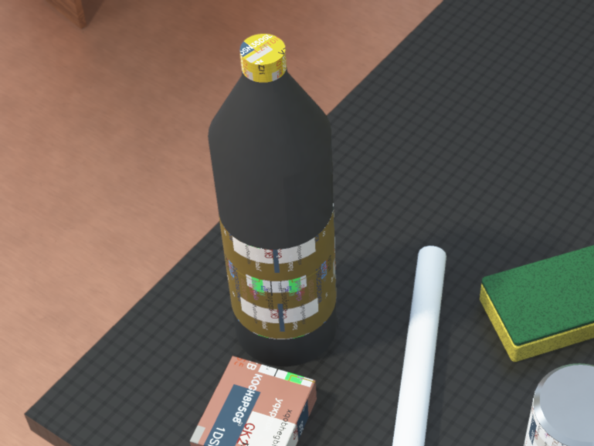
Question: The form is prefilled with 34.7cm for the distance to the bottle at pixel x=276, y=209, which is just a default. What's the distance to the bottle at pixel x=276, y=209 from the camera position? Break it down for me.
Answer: Real span ~ 8.5 cm
Endpoints: (217, 208), (332, 192)
Span in pixels = sqrt((332 - 217)**2 + (208 - 192)**2) = 116 px
Focal length ~ 1230 px
Distance from the camera = focal length * real span / span in pixels = 1230 * 8.5 / 116 = 90.1 cm
